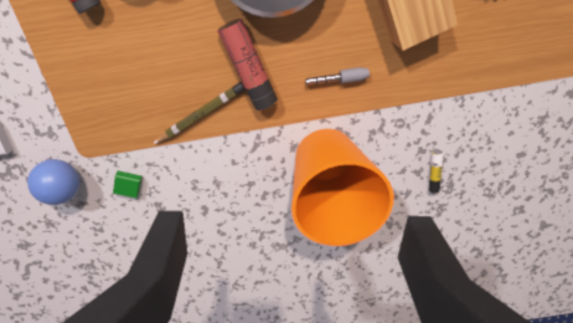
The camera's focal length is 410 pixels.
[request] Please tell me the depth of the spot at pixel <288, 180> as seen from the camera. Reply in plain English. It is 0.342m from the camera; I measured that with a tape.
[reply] According to the information above, 0.342m.
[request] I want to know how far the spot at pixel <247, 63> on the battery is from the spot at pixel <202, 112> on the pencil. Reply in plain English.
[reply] It comes to 0.052m.
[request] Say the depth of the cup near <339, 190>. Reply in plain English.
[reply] The camera is 0.327m from the cup near <339, 190>.
